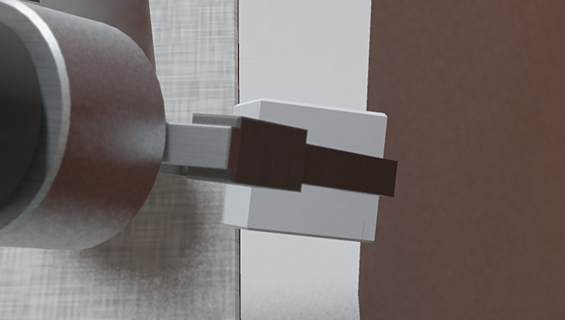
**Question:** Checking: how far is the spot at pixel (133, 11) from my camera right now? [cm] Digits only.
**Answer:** 66.9

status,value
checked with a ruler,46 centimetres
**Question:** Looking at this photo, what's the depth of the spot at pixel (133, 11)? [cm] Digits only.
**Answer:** 46

